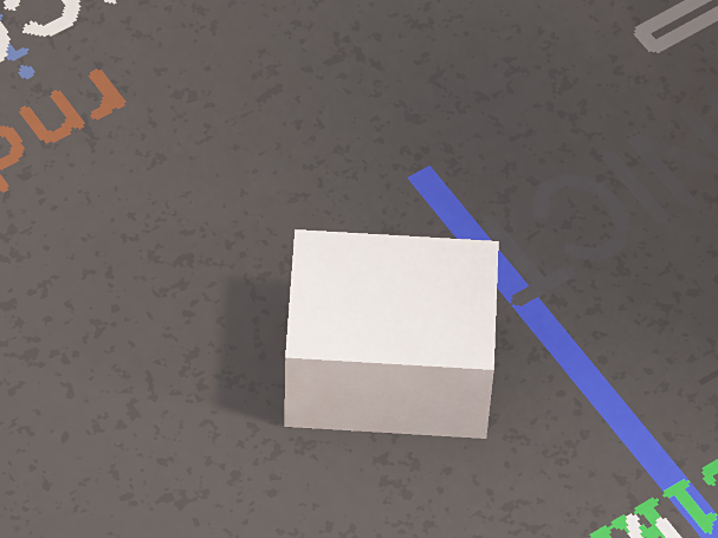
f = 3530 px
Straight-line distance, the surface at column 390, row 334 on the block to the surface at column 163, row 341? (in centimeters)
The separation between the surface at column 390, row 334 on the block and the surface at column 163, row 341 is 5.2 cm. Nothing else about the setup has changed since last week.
5.2 cm
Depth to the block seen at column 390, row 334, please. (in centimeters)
65.9 cm
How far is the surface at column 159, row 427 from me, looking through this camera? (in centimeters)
67.6 cm
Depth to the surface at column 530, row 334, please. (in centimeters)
69 cm
